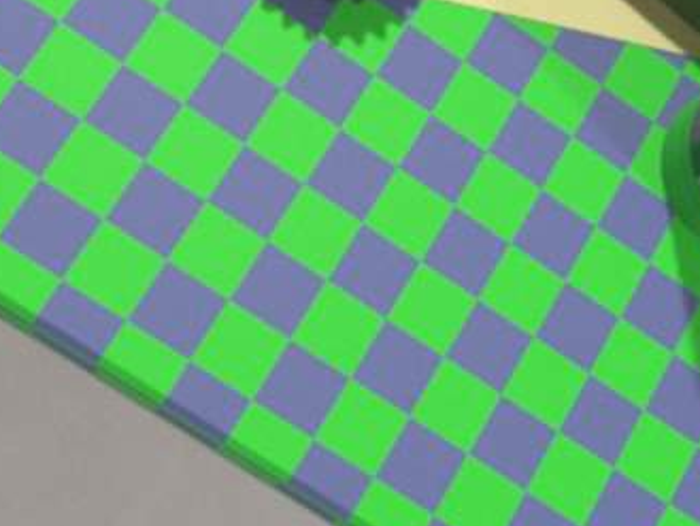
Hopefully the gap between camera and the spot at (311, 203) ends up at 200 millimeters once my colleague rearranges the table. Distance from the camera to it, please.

276 millimeters.

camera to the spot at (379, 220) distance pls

279 millimeters.

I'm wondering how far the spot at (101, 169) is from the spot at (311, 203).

48 millimeters.

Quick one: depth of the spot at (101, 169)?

267 millimeters.

